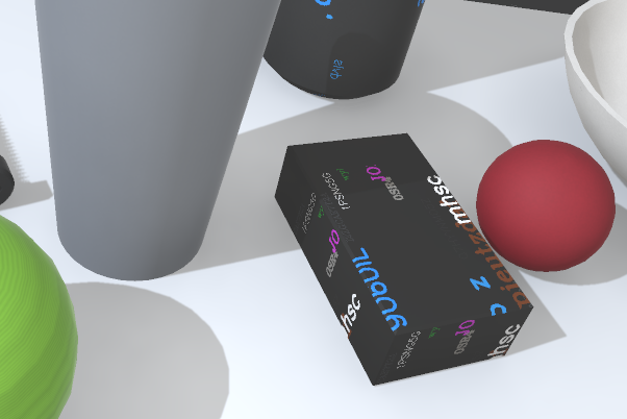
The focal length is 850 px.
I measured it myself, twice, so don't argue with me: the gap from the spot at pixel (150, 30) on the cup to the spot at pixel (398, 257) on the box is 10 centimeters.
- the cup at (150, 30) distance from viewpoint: 18 centimeters
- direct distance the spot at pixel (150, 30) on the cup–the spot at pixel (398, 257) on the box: 10 centimeters
